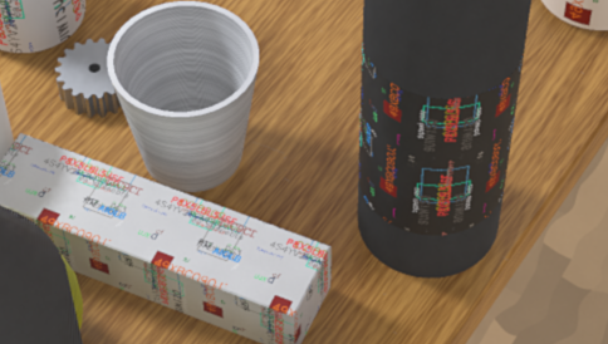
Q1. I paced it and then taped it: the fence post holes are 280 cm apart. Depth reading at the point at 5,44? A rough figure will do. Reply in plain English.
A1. Around 96 cm.

